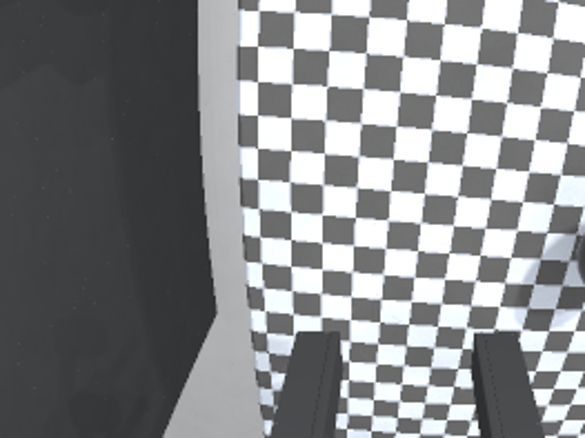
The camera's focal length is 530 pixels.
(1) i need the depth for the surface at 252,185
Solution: 22.2 cm
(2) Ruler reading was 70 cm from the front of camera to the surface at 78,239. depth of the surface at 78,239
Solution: 70 cm
